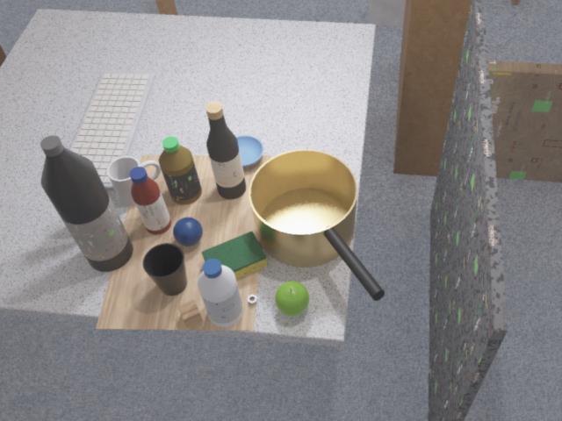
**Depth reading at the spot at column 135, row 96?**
57.5 inches

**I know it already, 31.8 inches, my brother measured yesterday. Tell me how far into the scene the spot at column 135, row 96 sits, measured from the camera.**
31.8 inches

